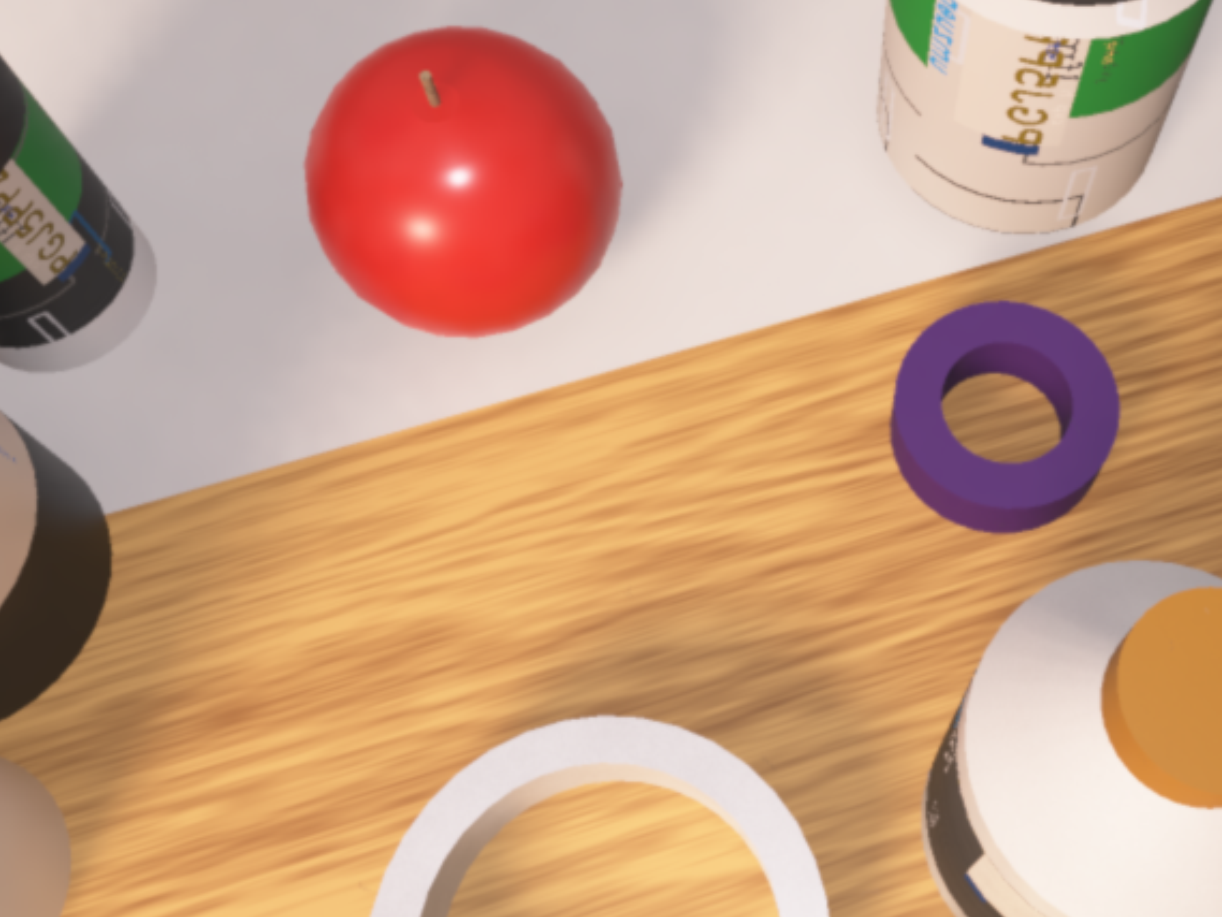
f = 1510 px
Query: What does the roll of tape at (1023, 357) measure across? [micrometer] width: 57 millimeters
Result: 57 millimeters
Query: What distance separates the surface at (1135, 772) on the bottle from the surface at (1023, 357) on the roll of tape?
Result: Roughly 179 millimeters
